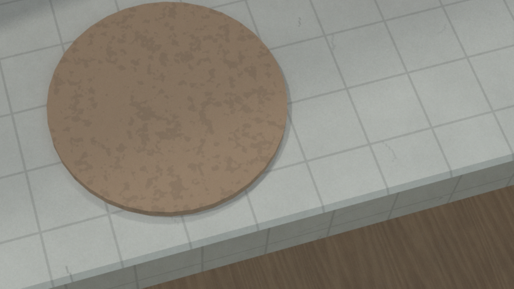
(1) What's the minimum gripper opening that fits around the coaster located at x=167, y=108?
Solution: Around 8.9 centimeters, I'd say.
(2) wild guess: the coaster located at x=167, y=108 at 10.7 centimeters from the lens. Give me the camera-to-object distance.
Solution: 39.8 centimeters or so.
